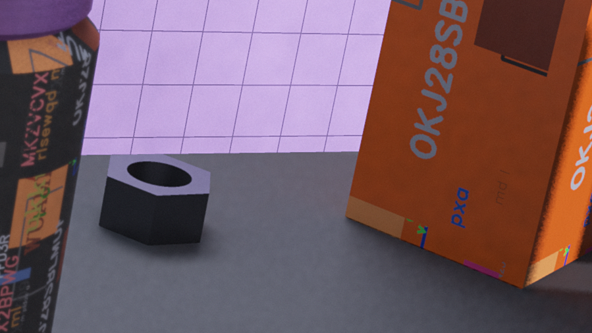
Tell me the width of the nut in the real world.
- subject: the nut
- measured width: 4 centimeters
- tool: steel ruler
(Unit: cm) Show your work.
Physical span ~ 4.0 cm (your figure)
There's nothing to calculate: the width is 4.0 cm.
